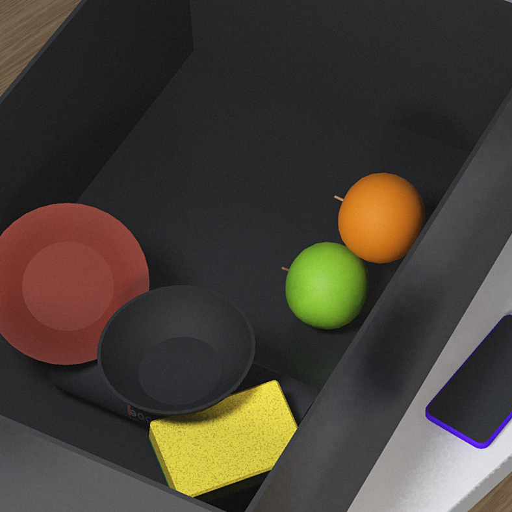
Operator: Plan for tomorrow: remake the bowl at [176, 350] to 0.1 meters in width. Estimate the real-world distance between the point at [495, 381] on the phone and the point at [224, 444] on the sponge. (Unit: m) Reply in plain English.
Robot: The direct distance between the point at [495, 381] on the phone and the point at [224, 444] on the sponge works out to 0.29 meters.
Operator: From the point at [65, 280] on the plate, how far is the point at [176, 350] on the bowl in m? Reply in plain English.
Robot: A straight line from the point at [65, 280] on the plate to the point at [176, 350] on the bowl would be 0.13 meters long.
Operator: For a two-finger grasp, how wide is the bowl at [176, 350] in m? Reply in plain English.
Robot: Width-wise, the bowl at [176, 350] comes in at 0.13 meters.
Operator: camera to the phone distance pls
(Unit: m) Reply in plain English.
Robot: The camera sees the phone at a depth of 1.94 meters.
